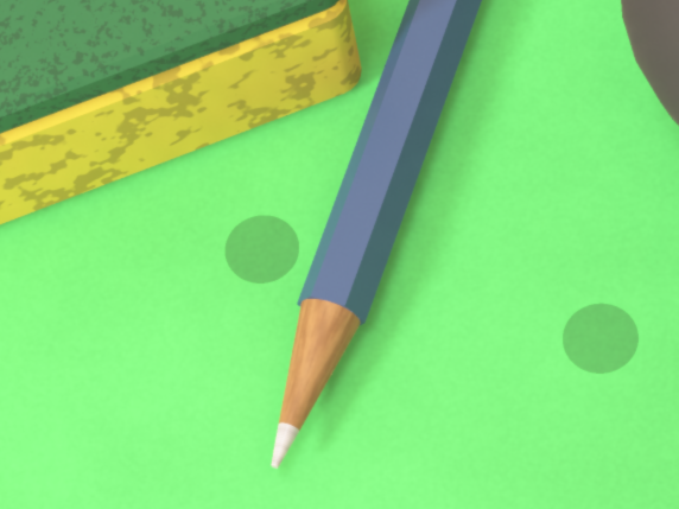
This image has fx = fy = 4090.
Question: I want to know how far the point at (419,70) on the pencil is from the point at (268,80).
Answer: 0.02 m

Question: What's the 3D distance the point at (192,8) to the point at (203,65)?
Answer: 0.009 m

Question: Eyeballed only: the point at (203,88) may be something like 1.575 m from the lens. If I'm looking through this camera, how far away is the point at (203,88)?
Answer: 0.514 m

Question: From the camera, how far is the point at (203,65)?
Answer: 0.509 m

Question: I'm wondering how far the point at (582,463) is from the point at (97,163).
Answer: 0.073 m

